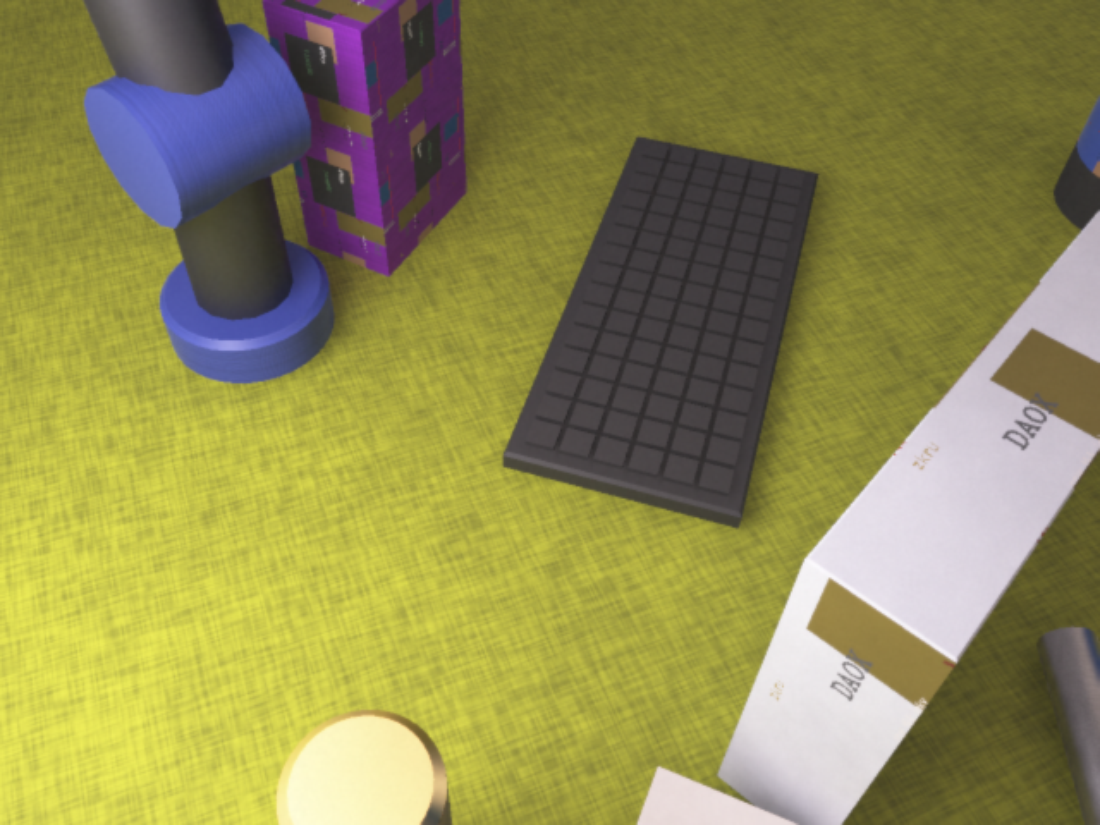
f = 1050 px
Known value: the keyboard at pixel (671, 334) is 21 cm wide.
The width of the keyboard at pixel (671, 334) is 21 cm.
